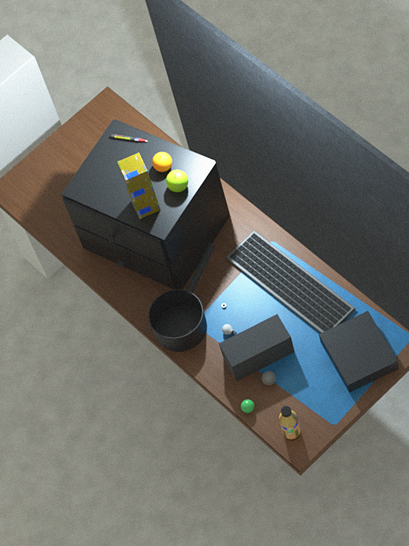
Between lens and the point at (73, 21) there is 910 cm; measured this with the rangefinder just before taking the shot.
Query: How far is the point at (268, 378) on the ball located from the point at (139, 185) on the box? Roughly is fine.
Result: Straight line: 86 cm.
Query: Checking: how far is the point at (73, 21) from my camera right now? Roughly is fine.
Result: The camera is 910 cm from the point at (73, 21).
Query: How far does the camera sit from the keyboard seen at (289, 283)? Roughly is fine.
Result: Depth: 682 cm.
